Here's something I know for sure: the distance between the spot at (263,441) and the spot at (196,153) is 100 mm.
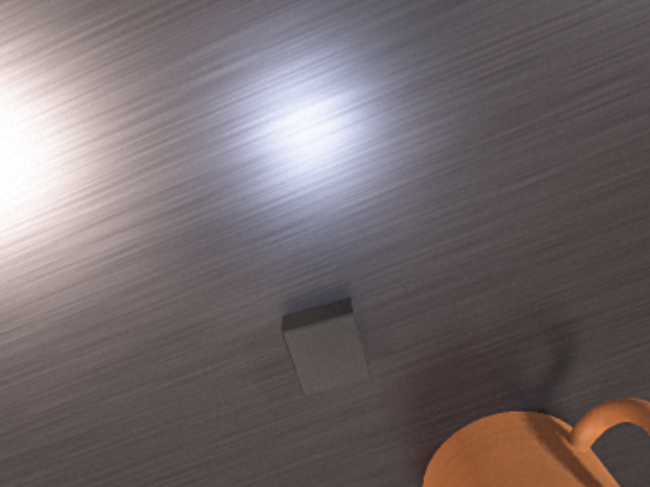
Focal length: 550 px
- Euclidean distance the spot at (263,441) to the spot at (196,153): 100 mm
